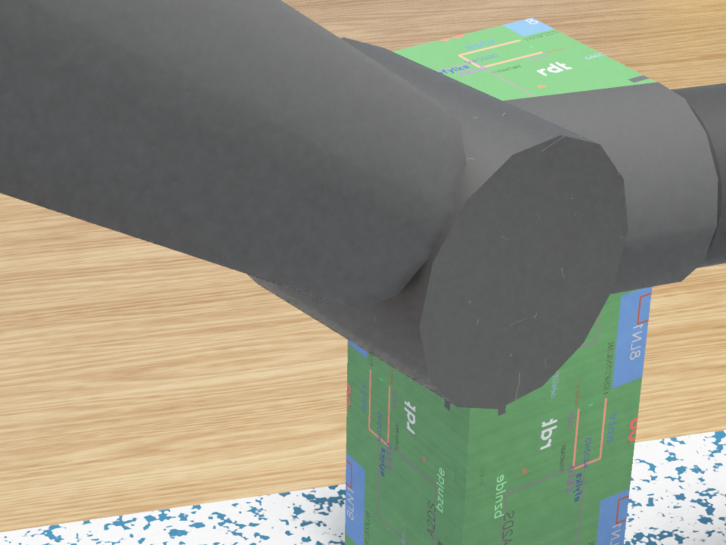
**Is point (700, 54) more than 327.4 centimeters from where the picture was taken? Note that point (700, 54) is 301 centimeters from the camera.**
No

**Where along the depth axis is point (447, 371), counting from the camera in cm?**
About 36.6 centimeters

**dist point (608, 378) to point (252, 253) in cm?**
About 22.6 centimeters

